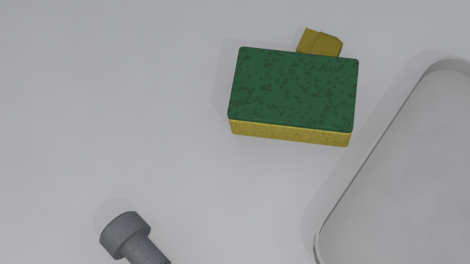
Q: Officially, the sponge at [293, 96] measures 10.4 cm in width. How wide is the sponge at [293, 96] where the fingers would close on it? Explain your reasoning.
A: Physical size = 10.4 cm (as stated)
Answer: 10.4 cm
